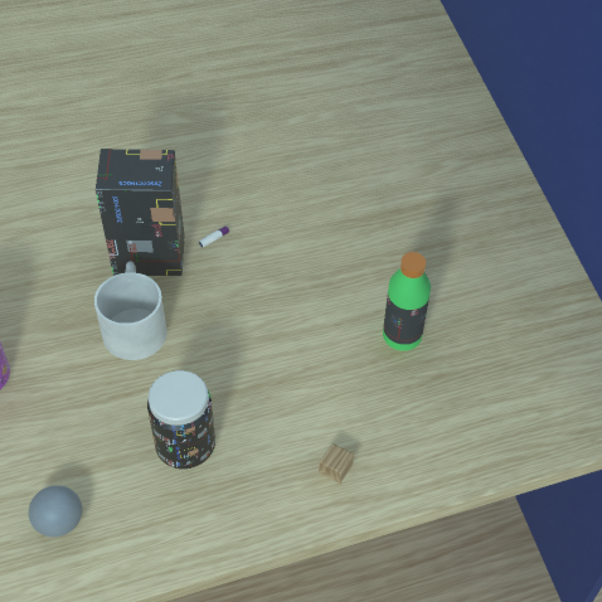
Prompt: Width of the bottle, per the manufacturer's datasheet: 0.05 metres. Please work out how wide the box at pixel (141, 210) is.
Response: About 0.09 metres

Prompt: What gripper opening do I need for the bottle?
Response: 0.05 metres

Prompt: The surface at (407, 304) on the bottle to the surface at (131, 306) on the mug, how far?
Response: About 0.35 metres

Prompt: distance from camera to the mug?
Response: About 1.39 metres

